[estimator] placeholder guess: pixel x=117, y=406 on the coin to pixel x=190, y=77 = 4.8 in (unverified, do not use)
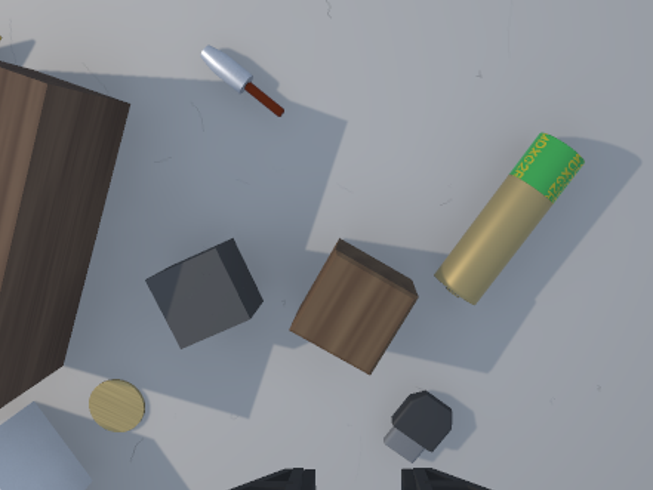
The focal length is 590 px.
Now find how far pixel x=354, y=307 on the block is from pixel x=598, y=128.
around 4.9 in

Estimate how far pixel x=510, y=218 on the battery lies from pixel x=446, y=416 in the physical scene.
around 3.6 in

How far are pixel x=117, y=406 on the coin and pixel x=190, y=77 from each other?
around 5.8 in

